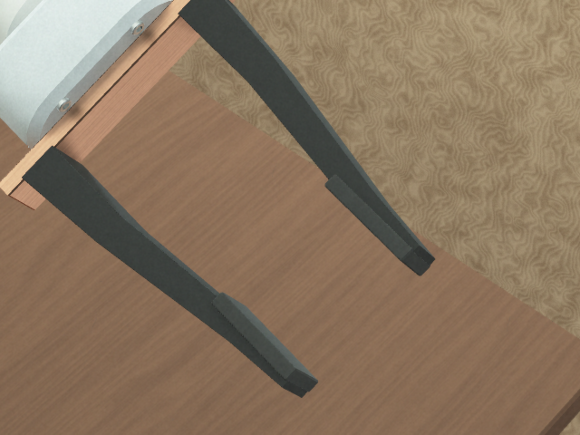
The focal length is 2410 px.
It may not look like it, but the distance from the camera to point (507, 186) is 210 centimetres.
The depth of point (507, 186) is 210 centimetres.
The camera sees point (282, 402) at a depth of 152.5 centimetres.
